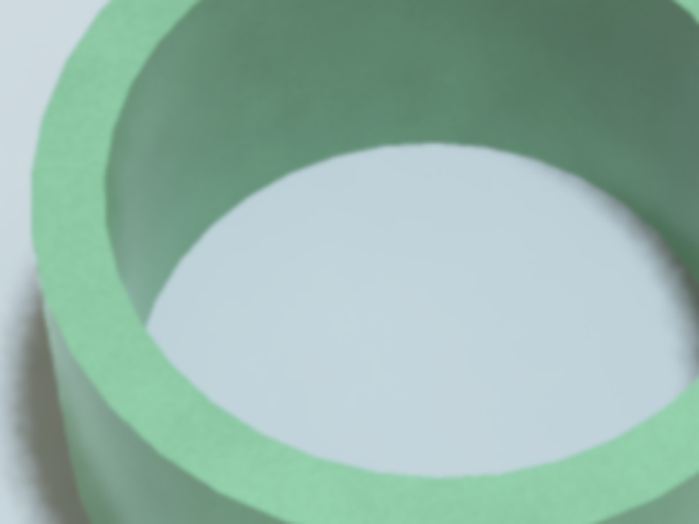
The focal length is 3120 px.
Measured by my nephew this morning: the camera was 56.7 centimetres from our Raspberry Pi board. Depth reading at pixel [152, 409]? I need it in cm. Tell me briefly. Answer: I'd say 33.8 centimetres.
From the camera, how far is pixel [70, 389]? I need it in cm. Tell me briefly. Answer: About 35.4 centimetres from the camera.
